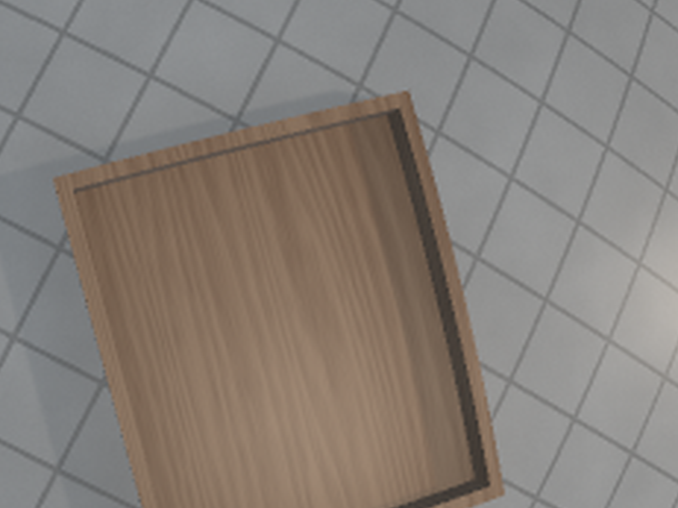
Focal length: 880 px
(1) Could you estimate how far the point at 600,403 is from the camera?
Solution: about 10.7 inches
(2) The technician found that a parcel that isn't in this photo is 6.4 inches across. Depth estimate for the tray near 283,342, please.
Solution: about 9.4 inches
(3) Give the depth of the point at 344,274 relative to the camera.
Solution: about 9.7 inches
